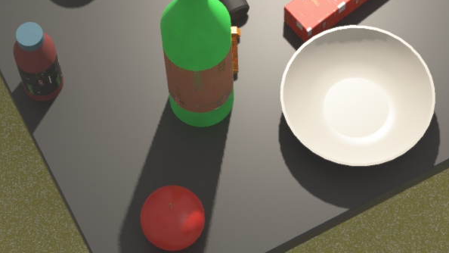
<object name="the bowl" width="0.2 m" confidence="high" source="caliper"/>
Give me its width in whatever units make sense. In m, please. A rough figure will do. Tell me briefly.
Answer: 0.2 m wide.
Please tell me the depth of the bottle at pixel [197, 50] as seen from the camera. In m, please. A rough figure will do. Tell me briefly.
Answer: The camera is 1.9 m from the bottle at pixel [197, 50].
